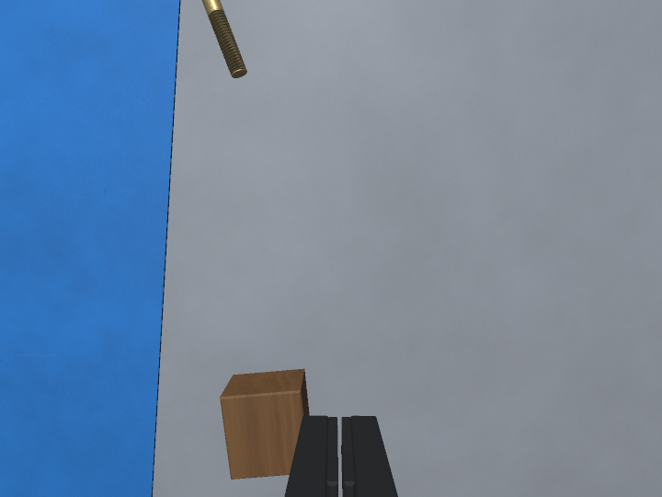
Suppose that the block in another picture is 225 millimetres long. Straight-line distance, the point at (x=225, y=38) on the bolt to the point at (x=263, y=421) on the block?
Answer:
177 millimetres
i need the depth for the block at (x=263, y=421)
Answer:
174 millimetres
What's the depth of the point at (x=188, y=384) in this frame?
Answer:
198 millimetres
